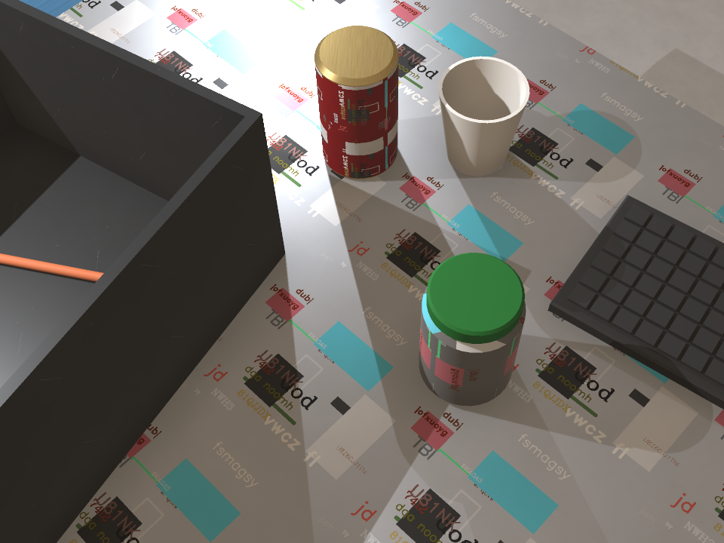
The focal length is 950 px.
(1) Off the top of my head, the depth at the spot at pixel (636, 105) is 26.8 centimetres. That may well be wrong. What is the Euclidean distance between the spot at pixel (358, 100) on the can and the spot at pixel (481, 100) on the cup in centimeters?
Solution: 13.6 centimetres
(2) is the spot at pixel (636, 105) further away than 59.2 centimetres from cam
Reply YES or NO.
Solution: YES
